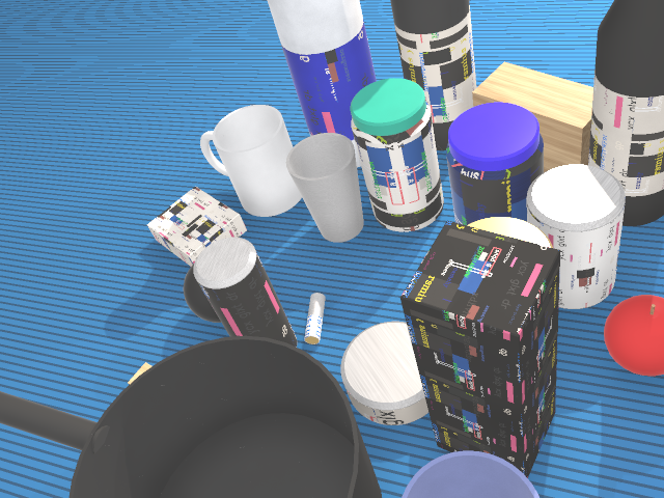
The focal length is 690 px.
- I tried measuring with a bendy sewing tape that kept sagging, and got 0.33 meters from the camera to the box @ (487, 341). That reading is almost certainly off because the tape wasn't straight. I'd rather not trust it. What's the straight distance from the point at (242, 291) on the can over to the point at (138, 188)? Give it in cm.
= 37.1
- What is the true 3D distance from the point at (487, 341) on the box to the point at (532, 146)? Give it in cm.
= 23
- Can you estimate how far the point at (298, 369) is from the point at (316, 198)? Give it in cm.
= 19.8
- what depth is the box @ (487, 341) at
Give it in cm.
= 38.7
